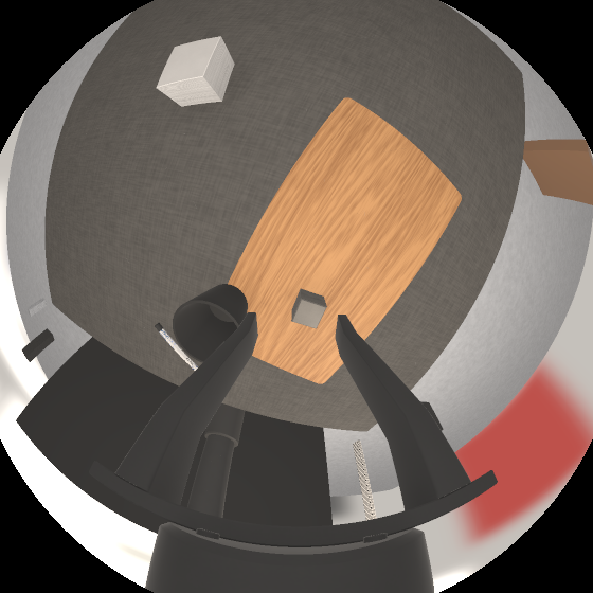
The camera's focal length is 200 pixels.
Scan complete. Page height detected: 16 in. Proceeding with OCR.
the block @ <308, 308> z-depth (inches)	9
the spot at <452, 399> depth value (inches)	58
